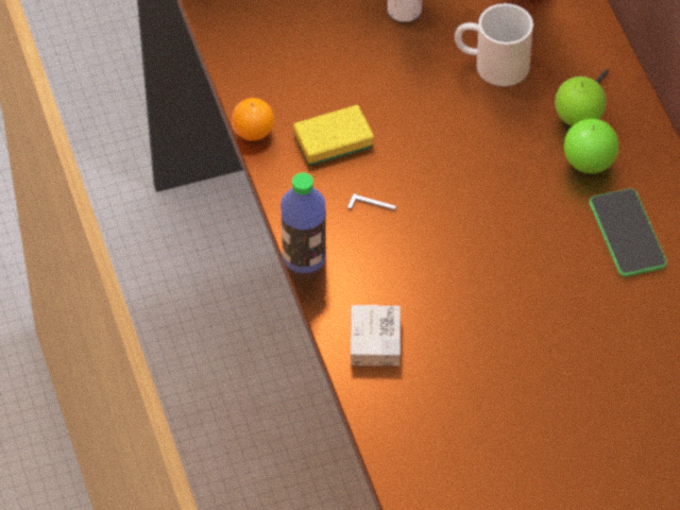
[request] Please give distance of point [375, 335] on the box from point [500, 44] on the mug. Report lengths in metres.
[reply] About 0.54 meters, straight-line.
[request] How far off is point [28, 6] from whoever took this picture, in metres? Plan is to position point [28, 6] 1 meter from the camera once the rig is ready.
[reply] Estimated at 5.59 meters.
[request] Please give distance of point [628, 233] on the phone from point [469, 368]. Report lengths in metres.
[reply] They're about 0.34 meters apart.
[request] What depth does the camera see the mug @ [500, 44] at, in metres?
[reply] Close to 4.33 meters.
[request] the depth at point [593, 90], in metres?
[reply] It's roughly 4.31 meters from the lens.
